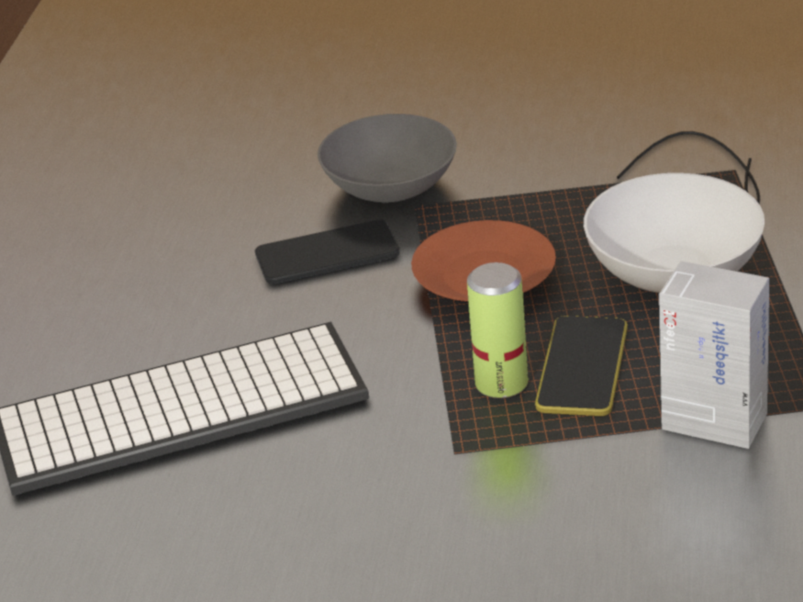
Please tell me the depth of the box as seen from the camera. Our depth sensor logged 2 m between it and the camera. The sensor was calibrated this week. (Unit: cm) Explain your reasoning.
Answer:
Depth = 200.0 cm (your figure)
Answer: 200.0 cm
